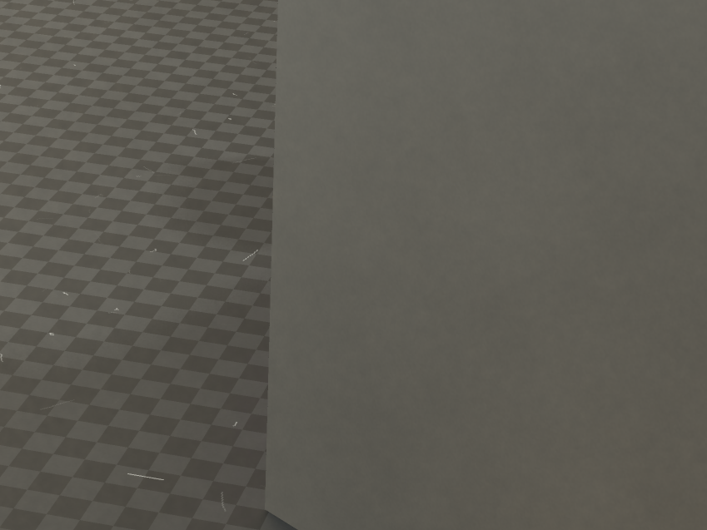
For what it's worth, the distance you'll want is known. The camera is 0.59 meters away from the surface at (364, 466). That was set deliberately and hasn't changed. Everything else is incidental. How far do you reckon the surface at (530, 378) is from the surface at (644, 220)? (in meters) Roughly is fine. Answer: 0.07
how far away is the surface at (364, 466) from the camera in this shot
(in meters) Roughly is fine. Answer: 0.59
